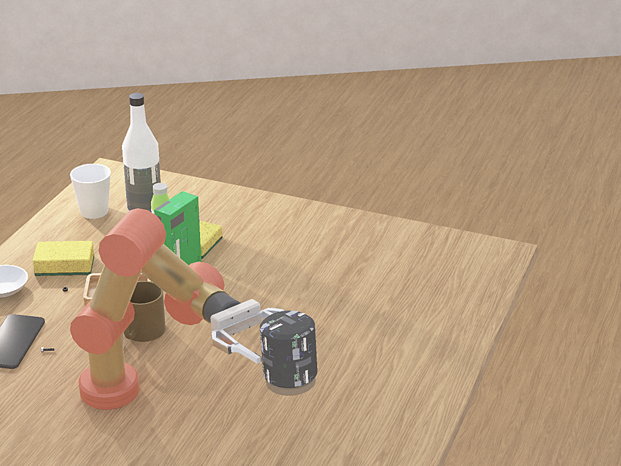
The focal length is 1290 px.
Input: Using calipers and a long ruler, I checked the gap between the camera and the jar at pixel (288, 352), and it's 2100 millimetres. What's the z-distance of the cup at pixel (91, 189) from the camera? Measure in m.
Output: 2.84 meters
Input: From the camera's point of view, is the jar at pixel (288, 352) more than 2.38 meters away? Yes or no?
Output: no
